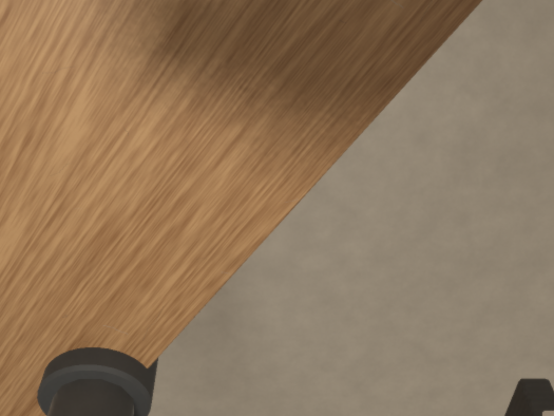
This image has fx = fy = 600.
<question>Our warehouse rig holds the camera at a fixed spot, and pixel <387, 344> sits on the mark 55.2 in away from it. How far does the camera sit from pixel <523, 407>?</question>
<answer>3.2 in.</answer>
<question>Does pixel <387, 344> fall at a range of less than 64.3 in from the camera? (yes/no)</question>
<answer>Yes.</answer>
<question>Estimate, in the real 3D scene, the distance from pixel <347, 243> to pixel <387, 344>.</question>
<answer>12.9 in.</answer>
